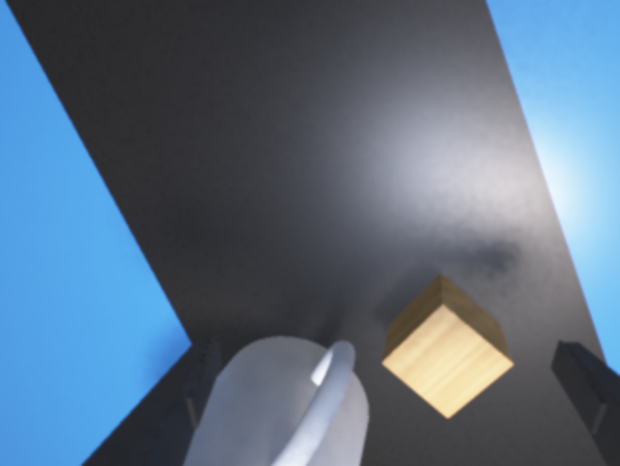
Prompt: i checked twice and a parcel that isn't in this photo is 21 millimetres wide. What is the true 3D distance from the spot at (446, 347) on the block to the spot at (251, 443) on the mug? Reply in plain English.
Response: Going straight from the spot at (446, 347) on the block to the spot at (251, 443) on the mug covers 88 millimetres.

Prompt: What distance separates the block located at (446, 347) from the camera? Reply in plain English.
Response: The block located at (446, 347) is at a depth of 176 millimetres.

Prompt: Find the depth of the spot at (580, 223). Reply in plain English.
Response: Along the camera's viewing axis, the spot at (580, 223) is 186 millimetres out.

